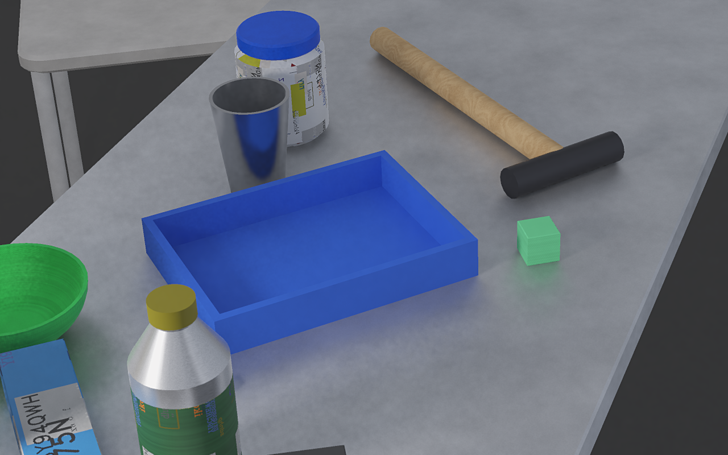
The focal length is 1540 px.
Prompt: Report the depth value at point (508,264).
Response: 1.204 metres

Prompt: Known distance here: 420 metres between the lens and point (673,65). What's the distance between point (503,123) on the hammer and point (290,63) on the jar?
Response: 0.193 metres

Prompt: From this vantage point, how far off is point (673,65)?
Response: Roughly 1.477 metres. The 420 metres figure must have the wrong number or unit.

